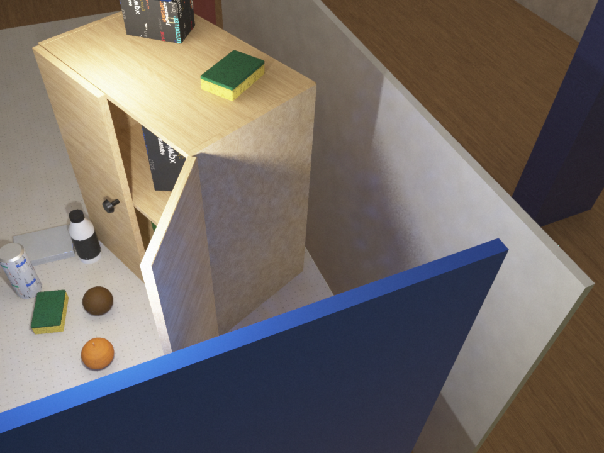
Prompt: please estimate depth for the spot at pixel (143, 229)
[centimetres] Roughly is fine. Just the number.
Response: 138

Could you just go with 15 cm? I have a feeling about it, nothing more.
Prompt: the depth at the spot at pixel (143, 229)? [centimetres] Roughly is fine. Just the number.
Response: 138

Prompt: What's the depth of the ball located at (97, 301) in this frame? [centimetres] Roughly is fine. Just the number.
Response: 118

